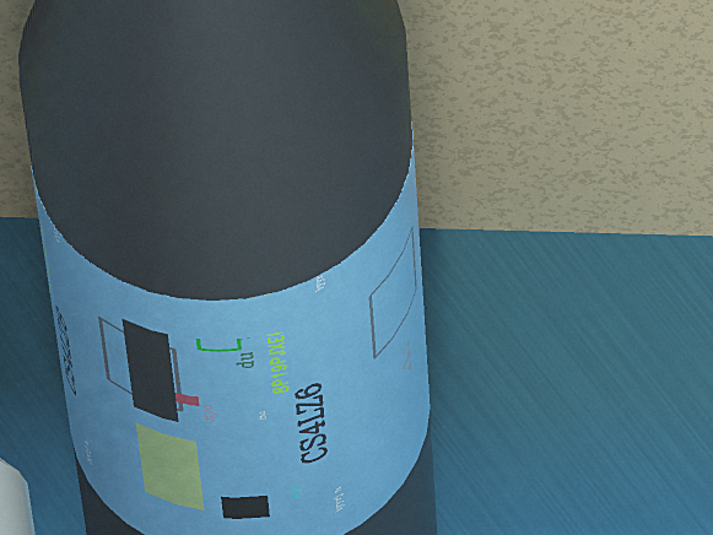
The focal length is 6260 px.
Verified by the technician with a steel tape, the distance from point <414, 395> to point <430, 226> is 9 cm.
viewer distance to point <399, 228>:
94 cm.
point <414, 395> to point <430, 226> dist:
9 cm.
